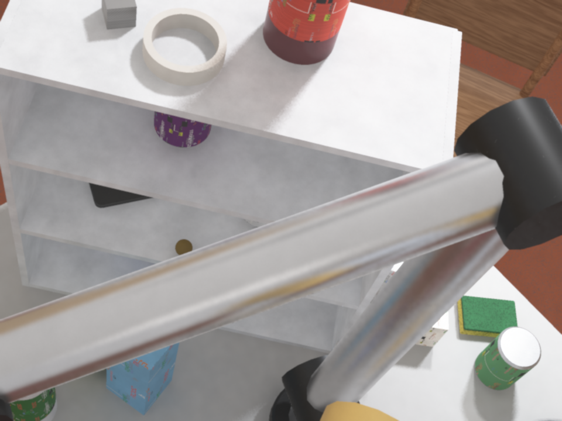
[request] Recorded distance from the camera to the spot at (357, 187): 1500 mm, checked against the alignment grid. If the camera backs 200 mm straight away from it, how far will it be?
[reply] 1700 mm.
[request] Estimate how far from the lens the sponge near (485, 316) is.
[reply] Around 1942 mm.
